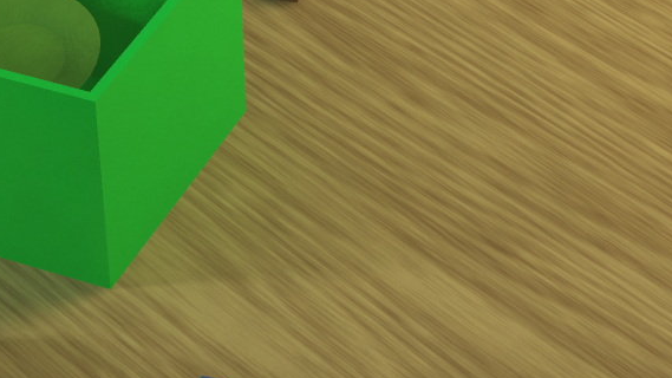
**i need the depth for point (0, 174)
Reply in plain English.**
The z-distance from the camera to point (0, 174) is 2.48 meters.

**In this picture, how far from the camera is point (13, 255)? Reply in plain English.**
The camera is separated from point (13, 255) by 2.54 meters.

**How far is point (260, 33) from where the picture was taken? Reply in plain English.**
The camera sees point (260, 33) at a depth of 2.83 meters.

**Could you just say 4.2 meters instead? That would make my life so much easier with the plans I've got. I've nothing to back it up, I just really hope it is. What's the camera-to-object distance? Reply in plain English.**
Measured from the camera, point (260, 33) is 2.83 meters away.

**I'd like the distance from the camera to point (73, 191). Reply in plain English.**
The camera depth at point (73, 191) is 2.45 meters.

